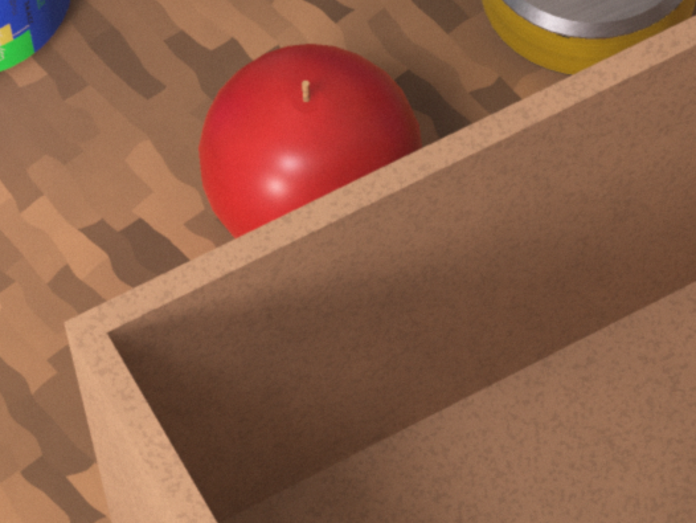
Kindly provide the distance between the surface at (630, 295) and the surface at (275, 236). roughly 20.4 centimeters
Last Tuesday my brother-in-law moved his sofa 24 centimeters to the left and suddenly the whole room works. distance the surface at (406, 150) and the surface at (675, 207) roughly 10 centimeters
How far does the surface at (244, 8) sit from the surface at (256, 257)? roughly 27.3 centimeters
